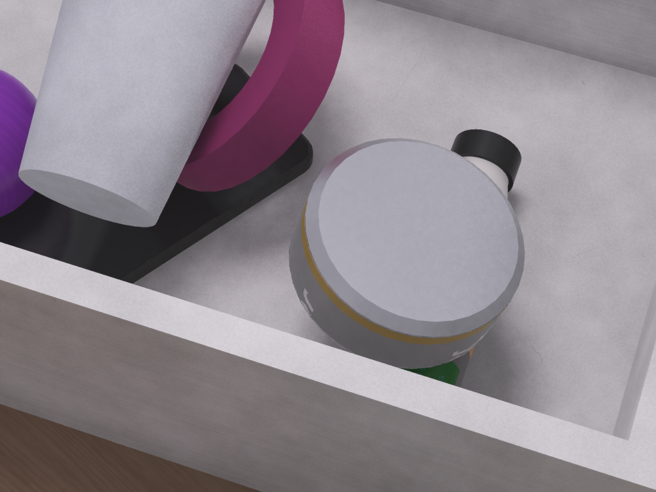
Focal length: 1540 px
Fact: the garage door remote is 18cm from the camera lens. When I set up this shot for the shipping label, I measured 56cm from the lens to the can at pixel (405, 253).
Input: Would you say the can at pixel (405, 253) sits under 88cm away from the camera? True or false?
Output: true
